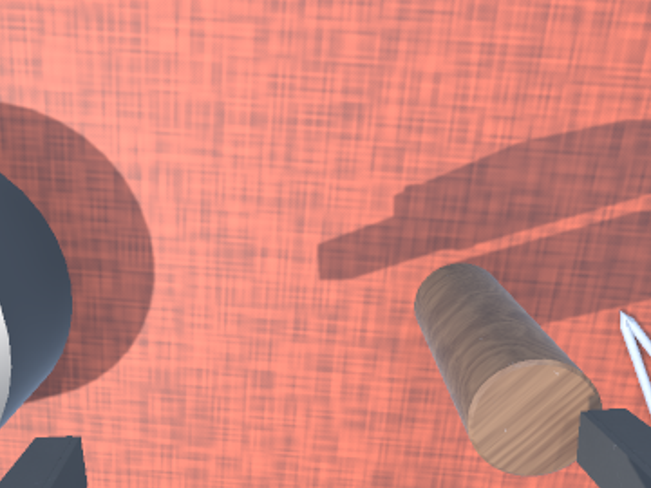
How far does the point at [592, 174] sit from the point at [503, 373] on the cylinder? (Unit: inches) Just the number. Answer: 3.8
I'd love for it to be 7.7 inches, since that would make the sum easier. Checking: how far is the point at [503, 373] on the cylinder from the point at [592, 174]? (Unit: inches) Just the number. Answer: 3.8
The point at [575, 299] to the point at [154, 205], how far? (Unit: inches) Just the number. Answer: 5.7
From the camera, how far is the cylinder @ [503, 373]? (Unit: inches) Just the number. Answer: 5.5
